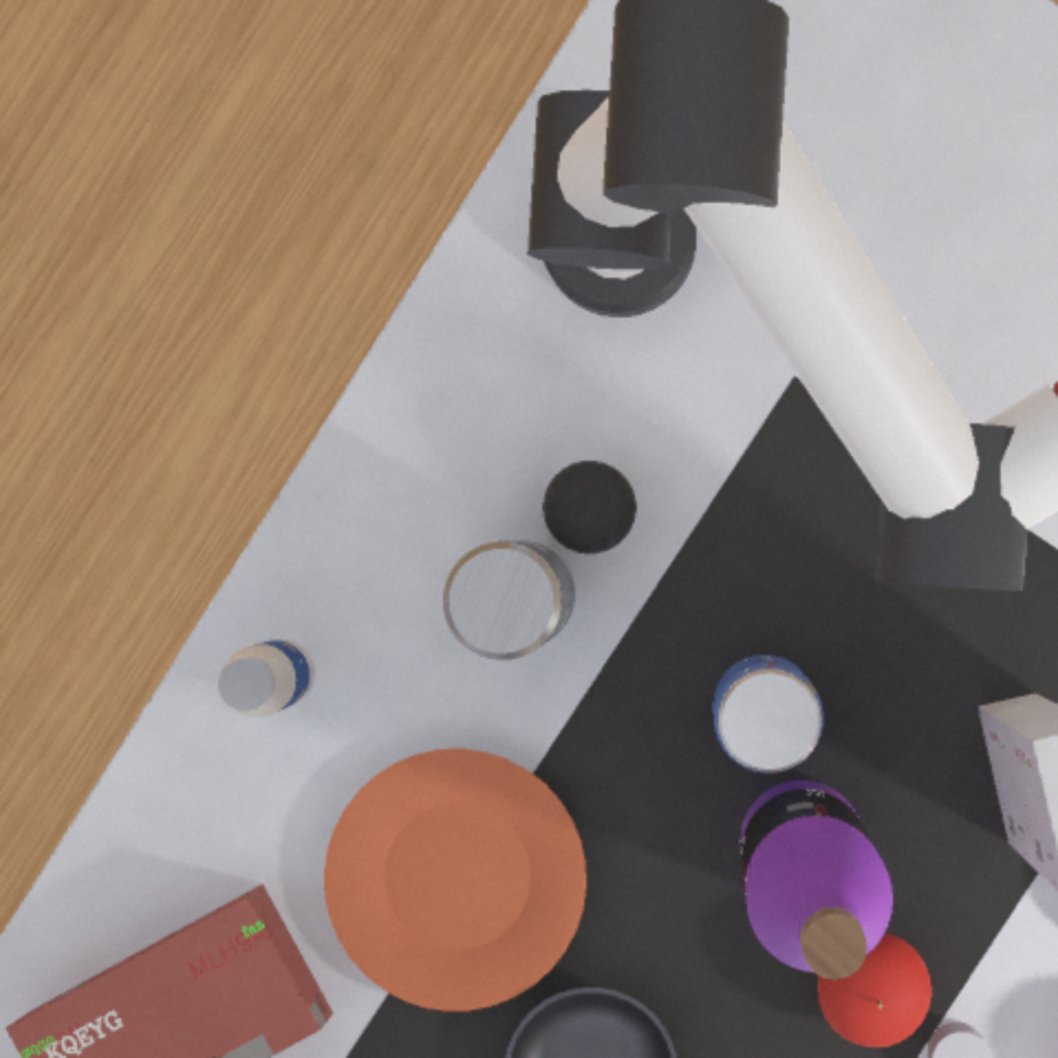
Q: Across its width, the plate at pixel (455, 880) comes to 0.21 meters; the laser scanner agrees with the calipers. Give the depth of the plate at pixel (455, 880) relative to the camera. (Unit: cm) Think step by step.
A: Physical span ~ 21.0 cm (your figure)
Edges: (325, 880), (585, 880)
Apparent span = 585 - 325 = 260 px
Focal length ~ 1900 px
Depth = focal length * physical span / apparent span = 1900 * 21.0 / 260 = 153.5 cm
